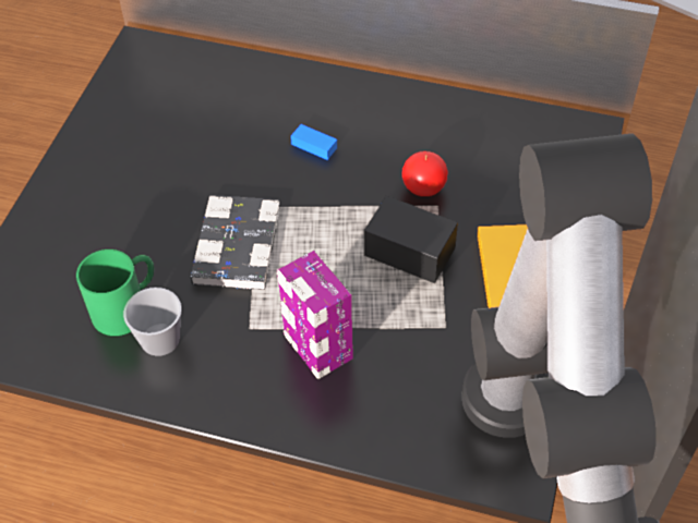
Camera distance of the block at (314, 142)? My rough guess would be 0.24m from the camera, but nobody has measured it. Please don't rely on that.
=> 1.918m.
